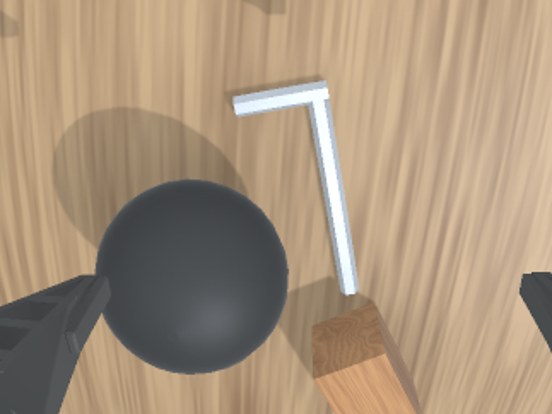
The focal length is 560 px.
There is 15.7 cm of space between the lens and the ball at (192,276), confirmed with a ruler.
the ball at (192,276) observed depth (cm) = 15.7
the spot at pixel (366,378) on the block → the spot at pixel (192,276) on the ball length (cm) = 8.9
